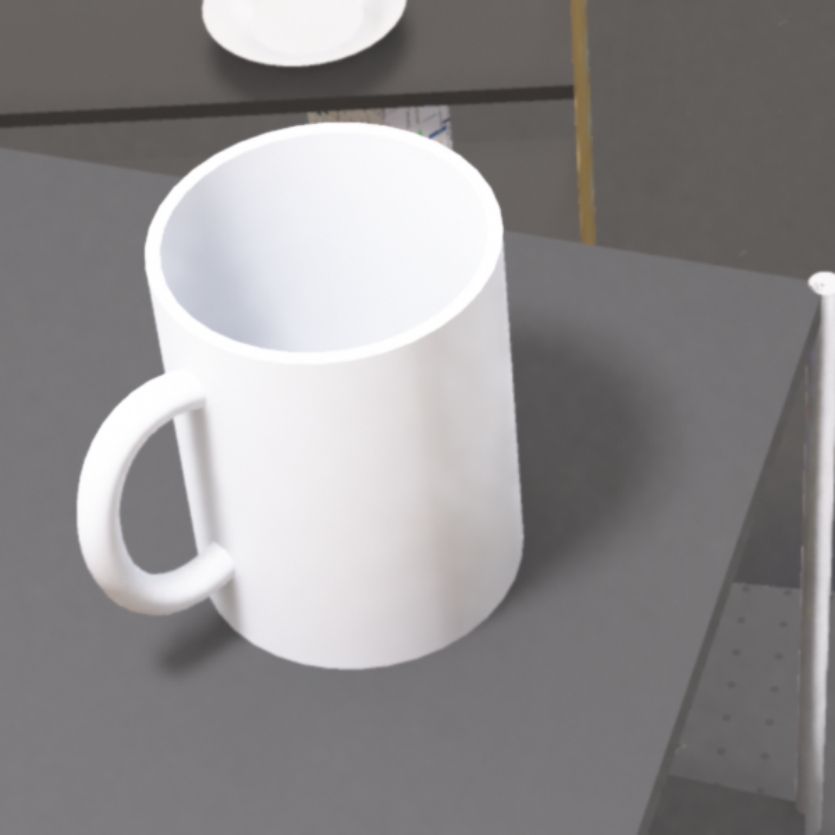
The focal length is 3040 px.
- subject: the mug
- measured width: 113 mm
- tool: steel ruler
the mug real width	113 mm
